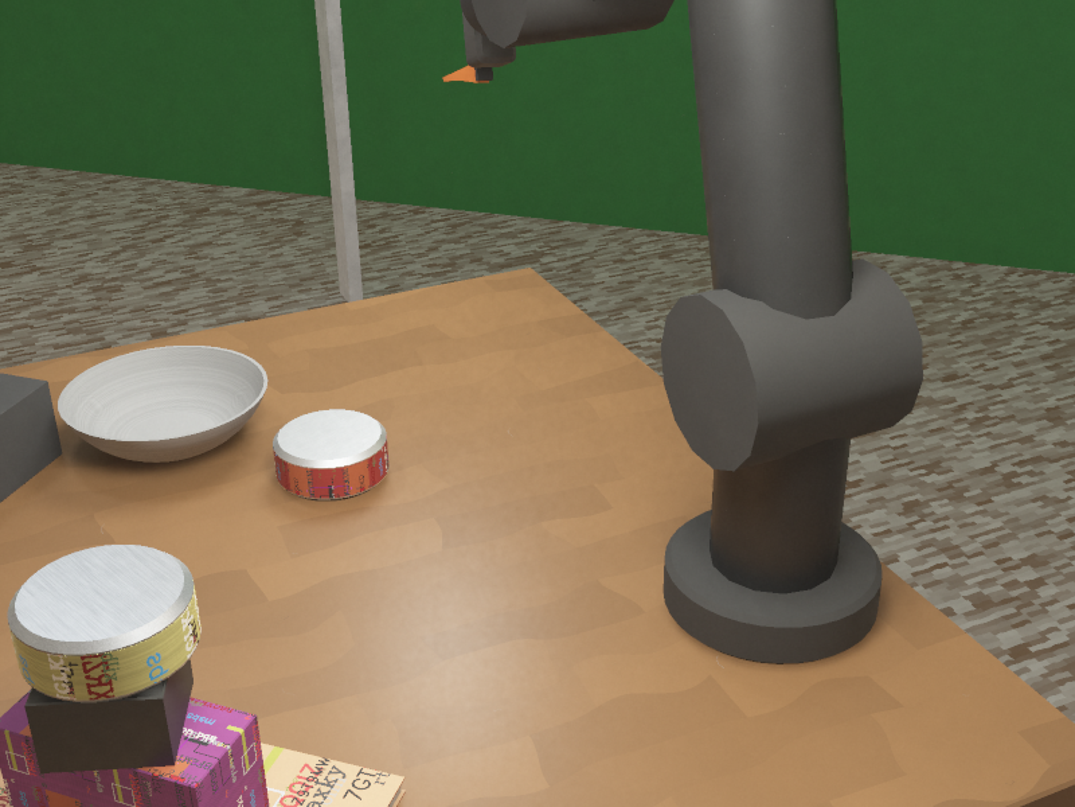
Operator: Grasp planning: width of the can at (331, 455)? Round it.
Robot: Around 8 cm across.
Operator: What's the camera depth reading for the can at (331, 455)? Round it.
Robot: The can at (331, 455) sits about 102 cm away.
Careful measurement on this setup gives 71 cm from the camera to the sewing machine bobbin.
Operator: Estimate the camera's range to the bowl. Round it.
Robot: It's 115 cm away.
